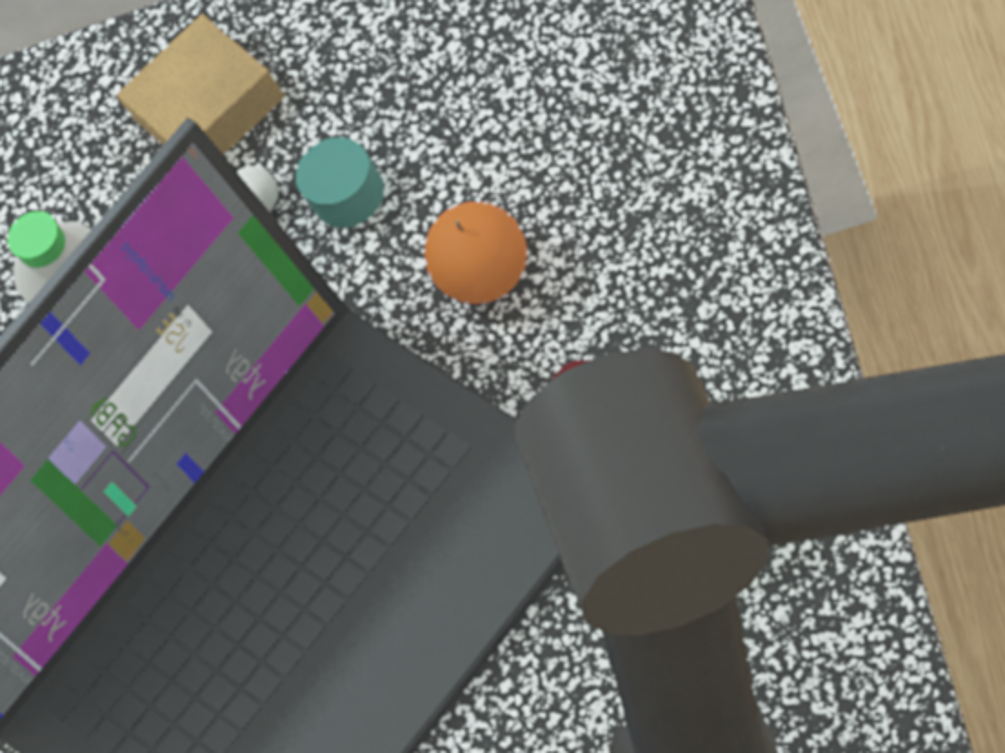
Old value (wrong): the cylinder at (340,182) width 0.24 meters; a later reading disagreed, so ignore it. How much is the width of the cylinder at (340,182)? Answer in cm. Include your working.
Depth: about 195.8 cm
Opposite edges: (310, 202), (372, 161)
Apparent span = sqrt((372 - 310)^2 + (202 - 161)^2) = 74 px
Focal length: about 3290 px
Physical span = depth * apparent span / focal length = 195.8 * 74 / 3290 = 4.4 cm
